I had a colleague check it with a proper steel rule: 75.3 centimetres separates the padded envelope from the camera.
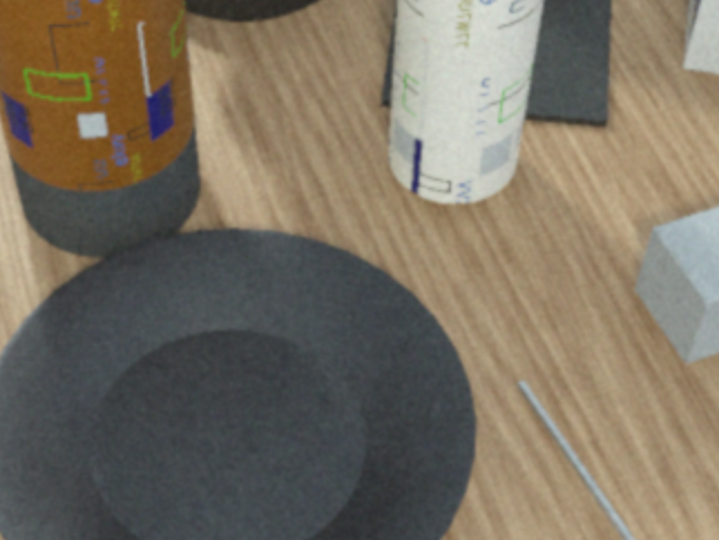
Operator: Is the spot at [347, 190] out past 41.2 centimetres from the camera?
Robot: Yes.
